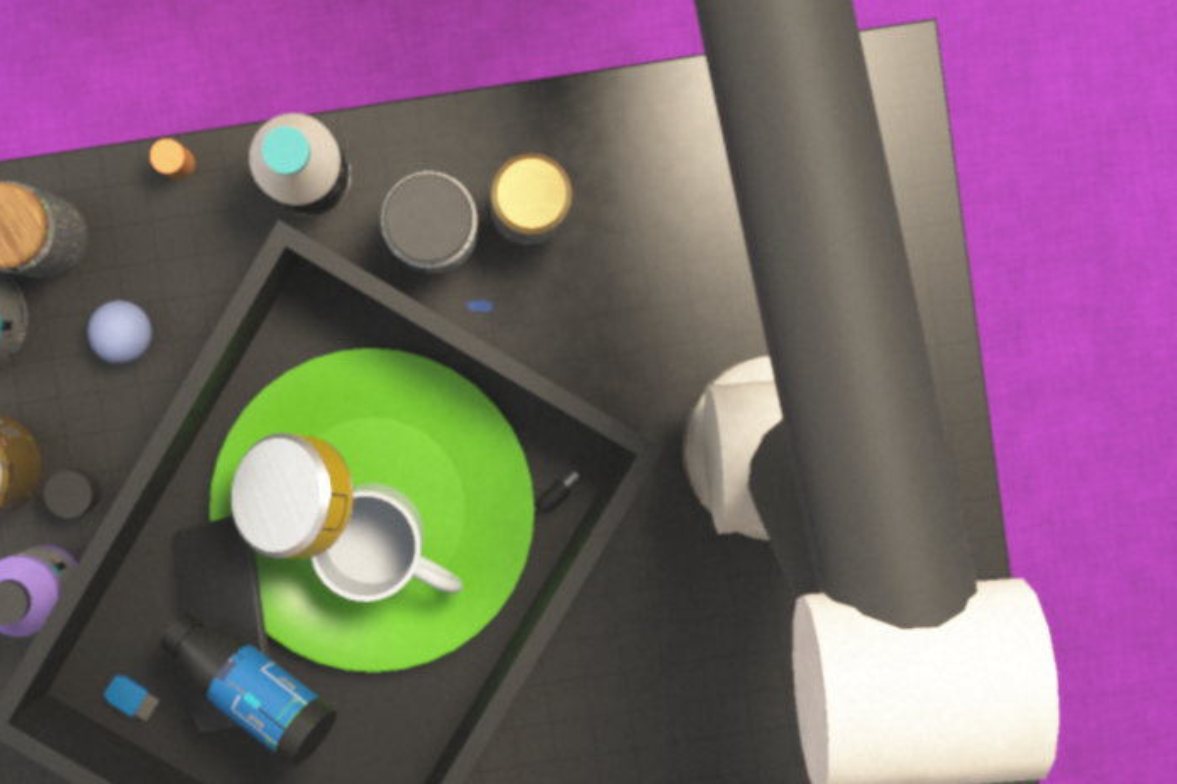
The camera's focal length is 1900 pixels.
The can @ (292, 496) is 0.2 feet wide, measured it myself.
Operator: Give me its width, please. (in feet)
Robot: 0.2 feet
